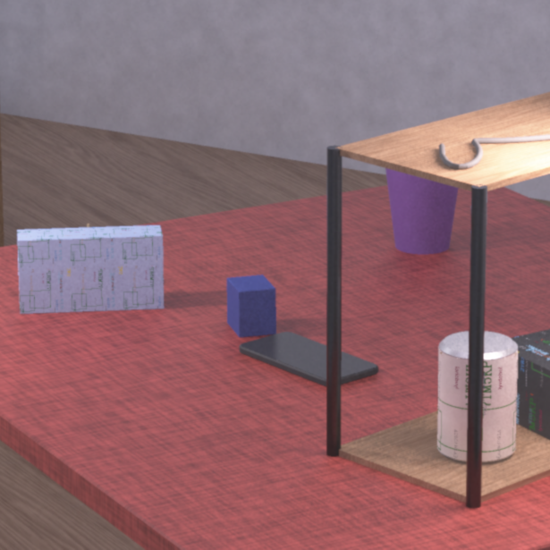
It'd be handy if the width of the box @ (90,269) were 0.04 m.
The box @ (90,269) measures 0.09 m across.
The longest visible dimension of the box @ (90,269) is 0.16 m.
